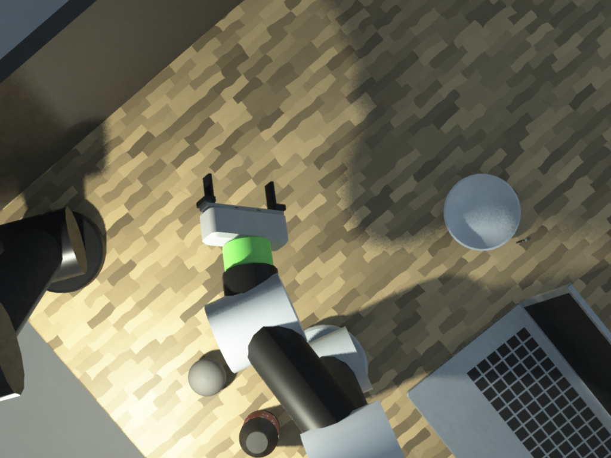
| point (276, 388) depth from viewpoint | 1.61 m |
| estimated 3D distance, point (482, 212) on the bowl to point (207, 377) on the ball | 0.48 m |
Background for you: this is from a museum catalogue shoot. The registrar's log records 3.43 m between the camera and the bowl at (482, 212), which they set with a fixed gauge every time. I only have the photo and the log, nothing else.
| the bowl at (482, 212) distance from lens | 3.43 m |
